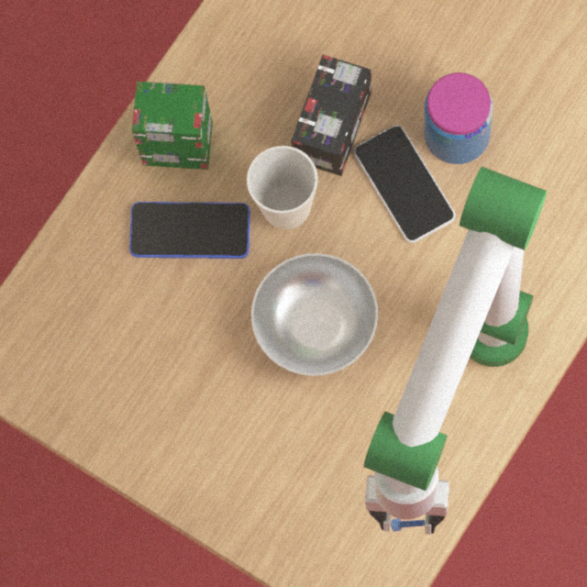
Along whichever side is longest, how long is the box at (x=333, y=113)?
around 14 centimetres

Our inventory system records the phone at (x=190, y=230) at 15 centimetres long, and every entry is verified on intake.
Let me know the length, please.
15 centimetres

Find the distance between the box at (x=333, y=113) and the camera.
around 304 centimetres

